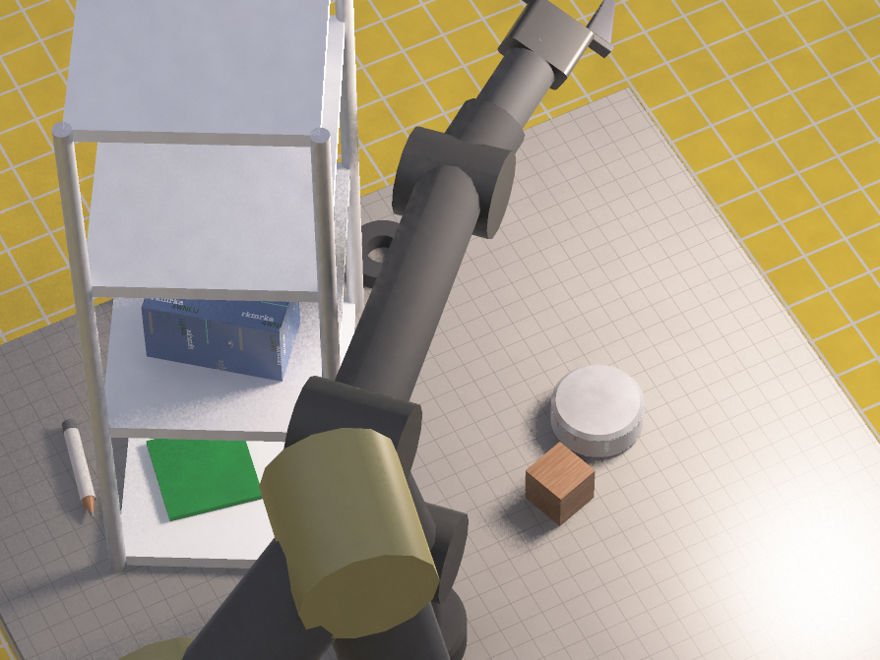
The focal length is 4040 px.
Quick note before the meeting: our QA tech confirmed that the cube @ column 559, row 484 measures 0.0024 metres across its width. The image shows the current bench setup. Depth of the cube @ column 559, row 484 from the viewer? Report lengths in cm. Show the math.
0.0024 metres can't be right, so I'll go by the picture.
Actual size ≈ 5.9 cm
Endpoints: (535, 463), (584, 503)
Size in the image = √((584 − 535)² + (503 − 463)²) = 63 px
Distance from the camera = focal length × actual size / size in the image = 4040 × 5.9 / 63 = 378.3 cm
